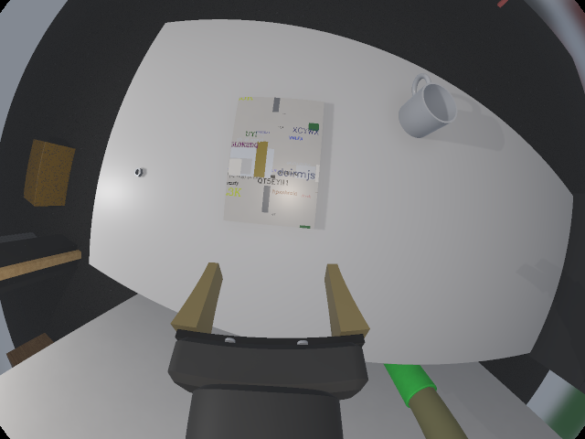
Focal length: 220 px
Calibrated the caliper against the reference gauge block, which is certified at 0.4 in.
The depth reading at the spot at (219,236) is 14.3 in.
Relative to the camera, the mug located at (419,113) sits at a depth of 11.2 in.
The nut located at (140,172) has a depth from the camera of 13.8 in.
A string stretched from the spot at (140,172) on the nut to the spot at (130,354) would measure 16.9 in.
